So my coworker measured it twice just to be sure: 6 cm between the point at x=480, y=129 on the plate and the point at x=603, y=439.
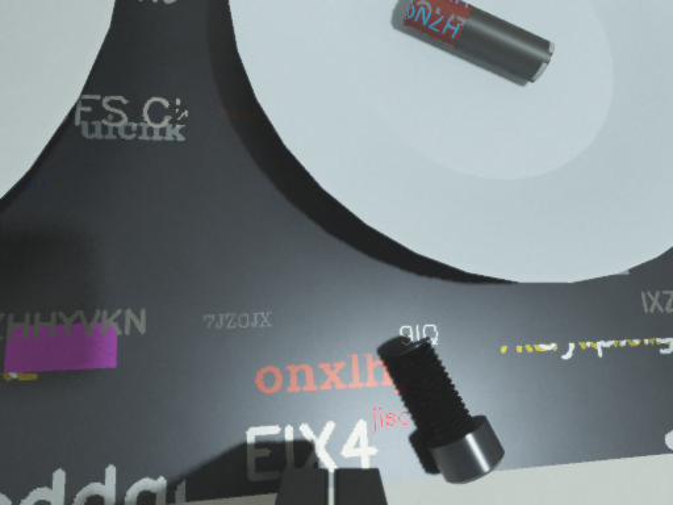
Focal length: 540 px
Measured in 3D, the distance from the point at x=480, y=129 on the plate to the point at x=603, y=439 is 6 cm.
